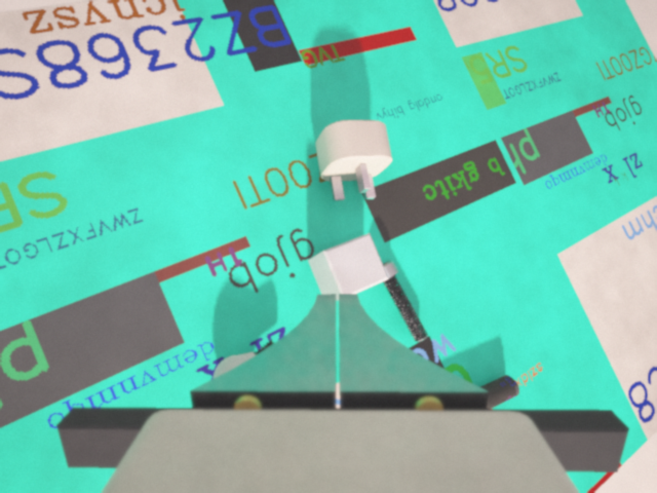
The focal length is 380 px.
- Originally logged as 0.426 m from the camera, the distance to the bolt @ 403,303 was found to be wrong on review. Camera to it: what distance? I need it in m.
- 0.242 m.
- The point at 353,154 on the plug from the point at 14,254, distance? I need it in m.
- 0.184 m.
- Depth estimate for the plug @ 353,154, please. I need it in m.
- 0.22 m.
